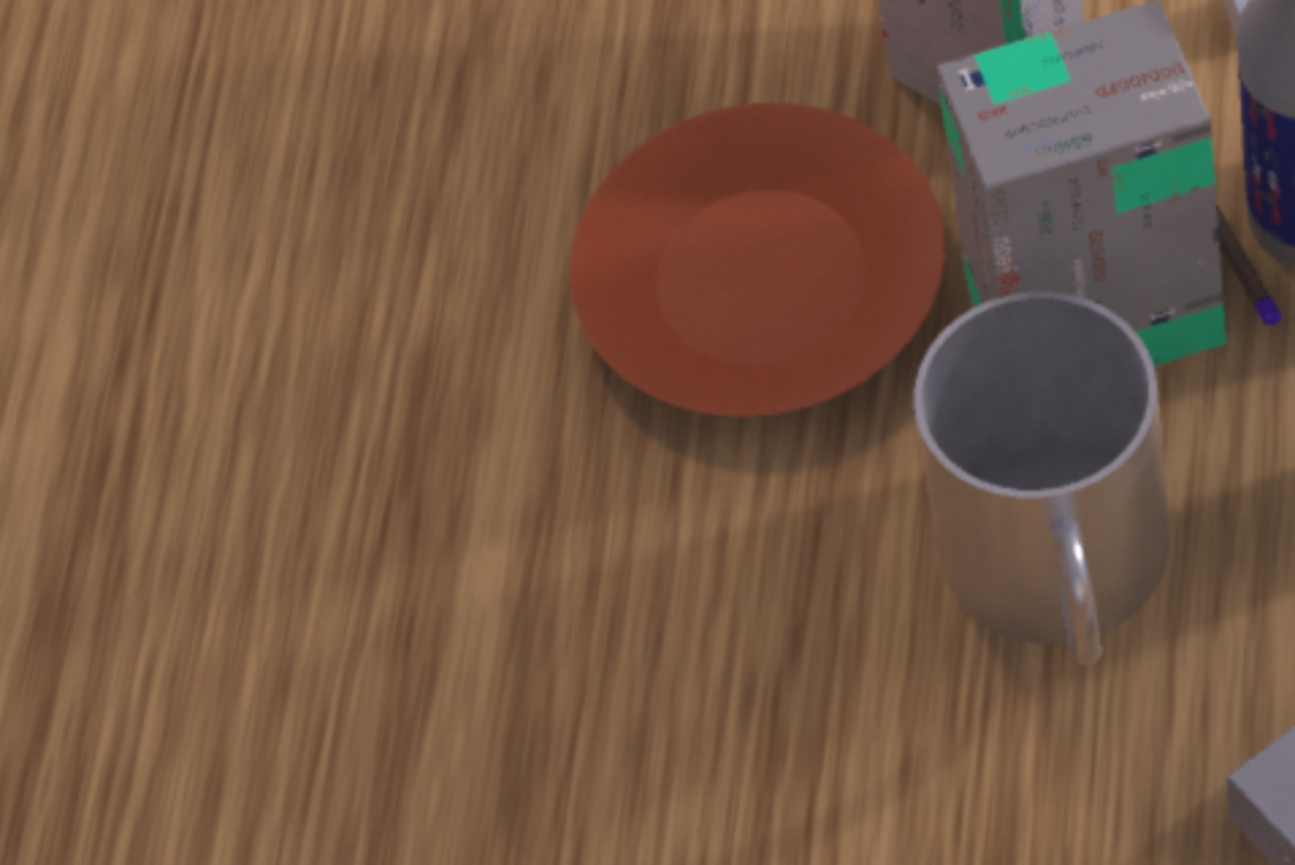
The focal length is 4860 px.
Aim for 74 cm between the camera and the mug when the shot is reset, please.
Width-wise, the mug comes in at 9 cm.
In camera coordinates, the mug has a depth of 190 cm.
